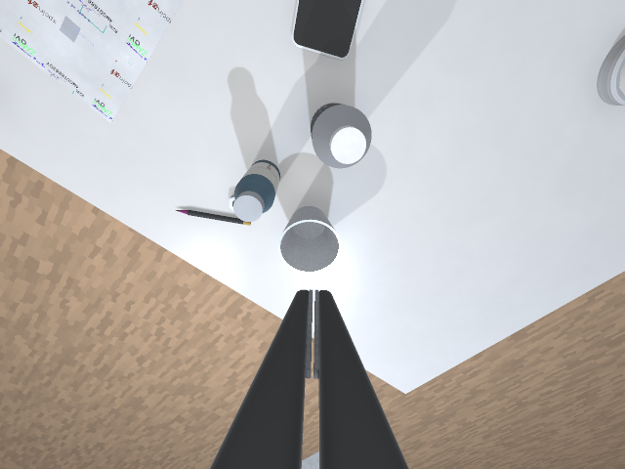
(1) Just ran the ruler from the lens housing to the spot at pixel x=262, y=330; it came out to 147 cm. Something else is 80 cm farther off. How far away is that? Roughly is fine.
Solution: 227 cm.
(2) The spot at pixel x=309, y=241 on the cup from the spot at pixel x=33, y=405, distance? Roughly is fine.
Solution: 262 cm.
